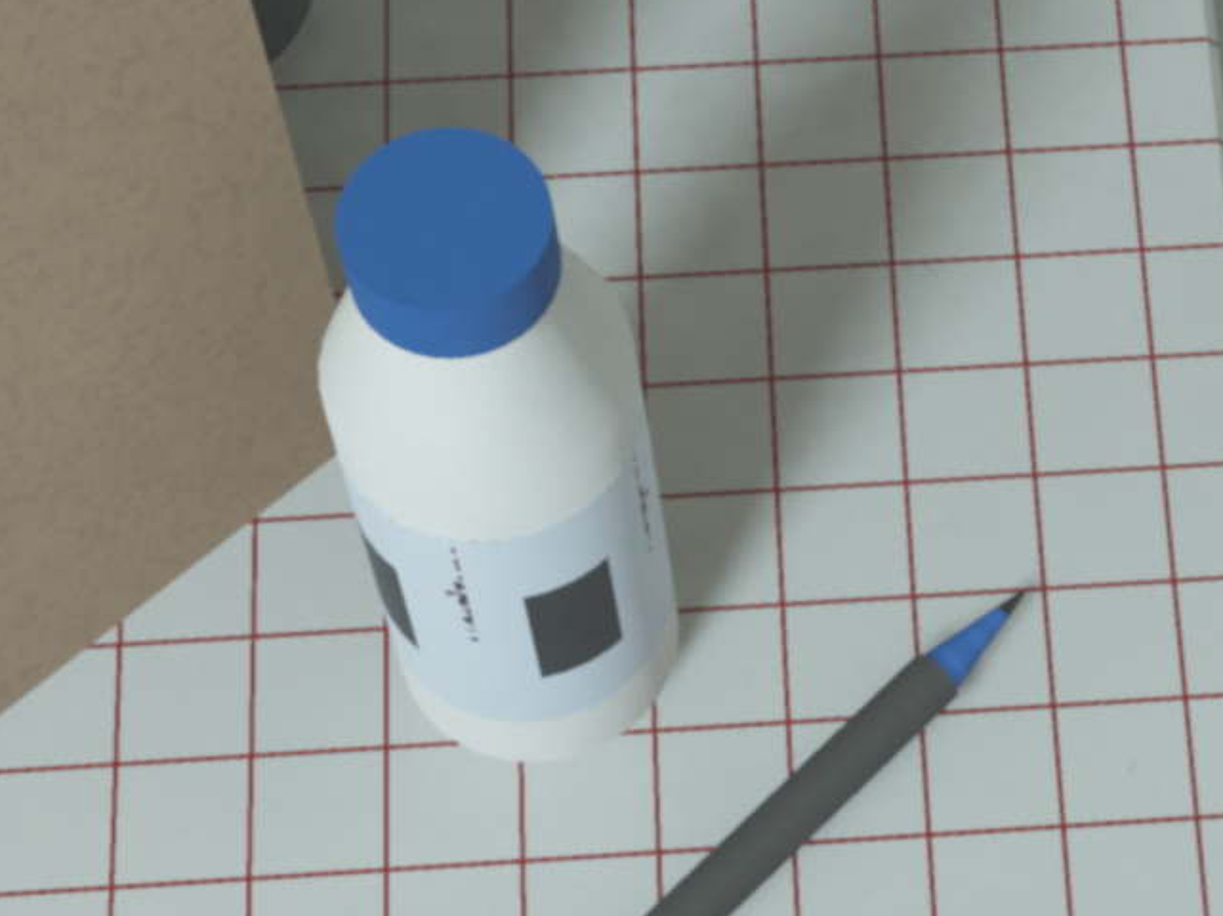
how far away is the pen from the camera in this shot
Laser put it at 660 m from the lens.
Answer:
Roughly 658 mm. The 660 m figure must have the wrong number or unit.
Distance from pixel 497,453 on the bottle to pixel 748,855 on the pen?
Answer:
95 mm
